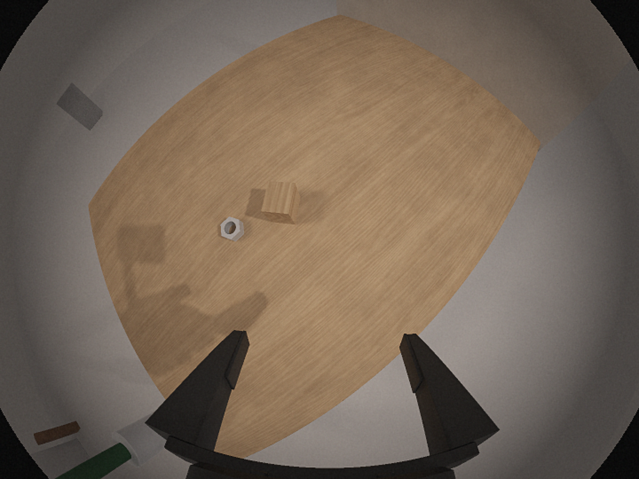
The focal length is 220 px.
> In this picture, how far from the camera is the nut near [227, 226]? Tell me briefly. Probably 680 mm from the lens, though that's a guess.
266 mm.
